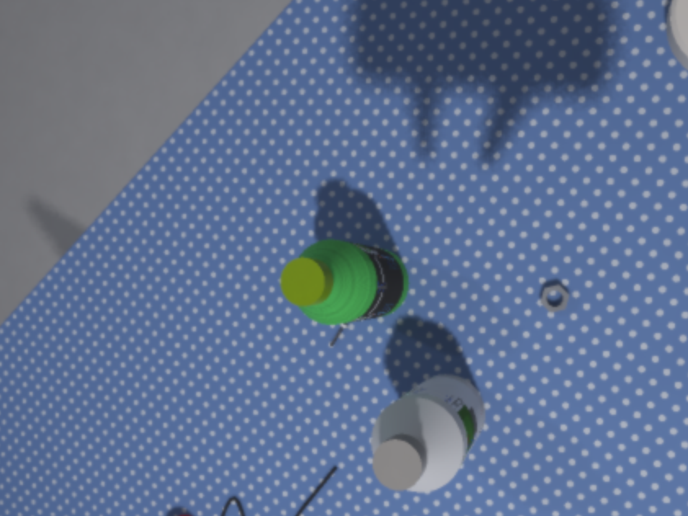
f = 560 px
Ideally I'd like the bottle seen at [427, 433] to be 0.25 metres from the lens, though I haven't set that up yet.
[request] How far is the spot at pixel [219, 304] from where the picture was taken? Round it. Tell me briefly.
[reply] Maybe 0.53 metres.
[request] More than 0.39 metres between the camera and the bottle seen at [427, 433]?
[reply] No.
